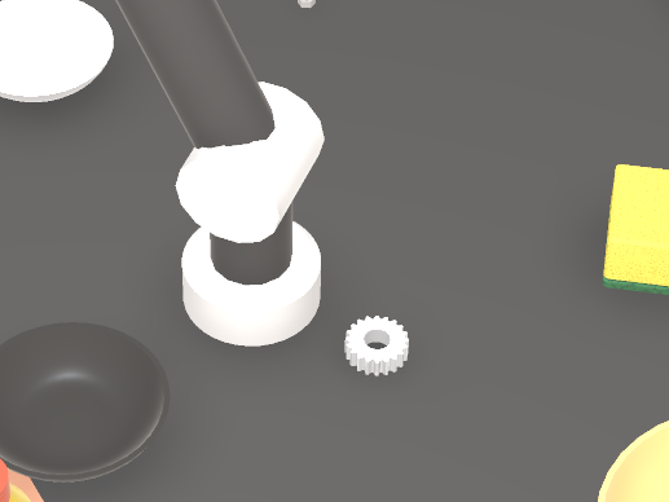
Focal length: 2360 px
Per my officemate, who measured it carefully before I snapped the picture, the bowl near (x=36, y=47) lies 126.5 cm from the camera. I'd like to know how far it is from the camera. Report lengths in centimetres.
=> 126.5
